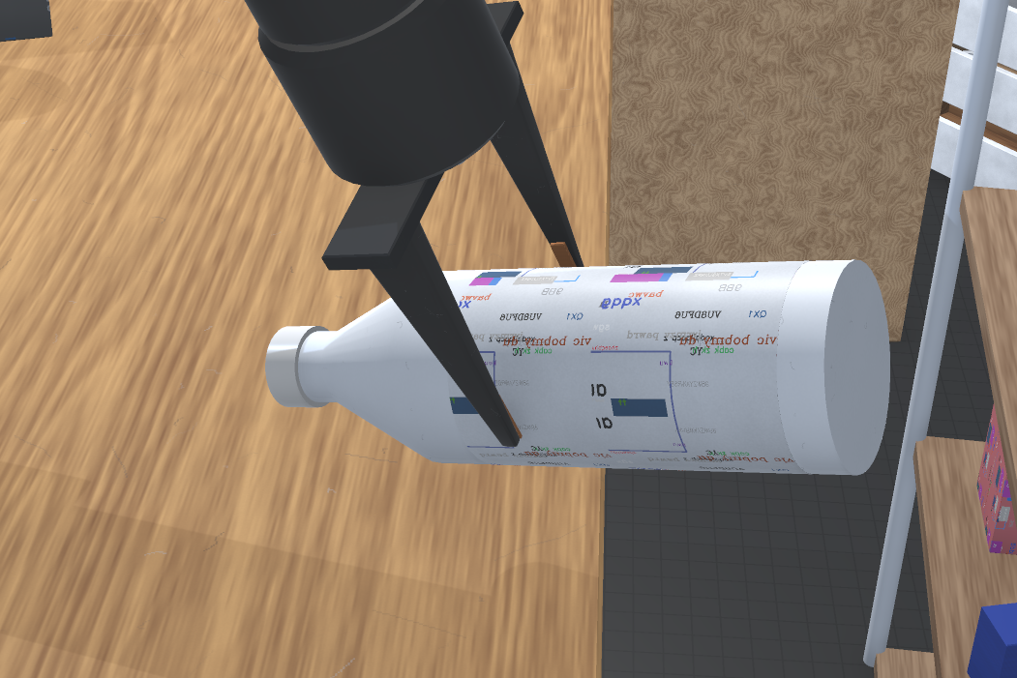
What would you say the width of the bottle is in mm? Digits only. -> 66
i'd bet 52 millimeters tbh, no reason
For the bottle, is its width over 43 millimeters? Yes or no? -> Yes.
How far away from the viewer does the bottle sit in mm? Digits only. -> 566
